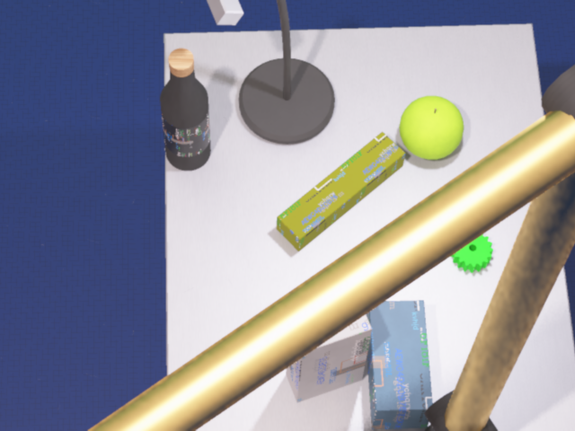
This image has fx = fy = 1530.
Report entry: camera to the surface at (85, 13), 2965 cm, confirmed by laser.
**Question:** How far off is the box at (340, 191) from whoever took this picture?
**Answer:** 1952 mm

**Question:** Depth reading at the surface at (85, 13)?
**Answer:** 2965 cm can't be right. It looks like about 2965 mm.

